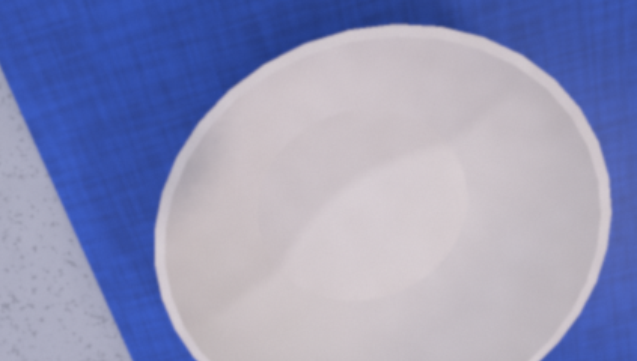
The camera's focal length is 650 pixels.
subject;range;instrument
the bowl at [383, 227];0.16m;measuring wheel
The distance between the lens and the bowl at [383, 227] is 0.16m.
